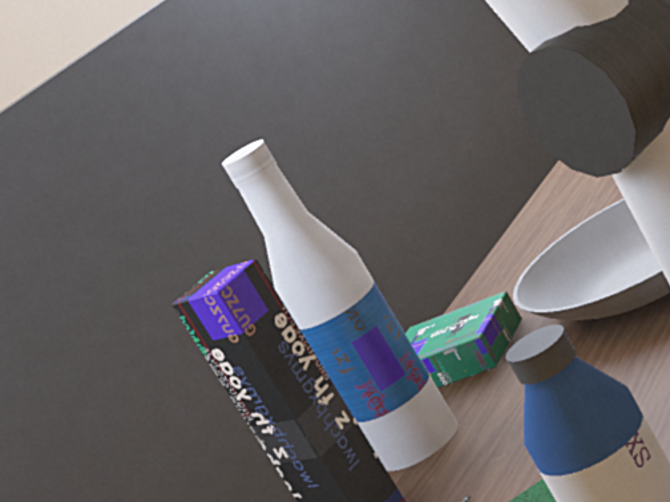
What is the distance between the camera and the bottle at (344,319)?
105.9 cm

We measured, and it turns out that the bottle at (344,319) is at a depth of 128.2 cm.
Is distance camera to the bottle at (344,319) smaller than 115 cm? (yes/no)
no

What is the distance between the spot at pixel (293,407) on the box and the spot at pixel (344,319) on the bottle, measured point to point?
13.4 cm

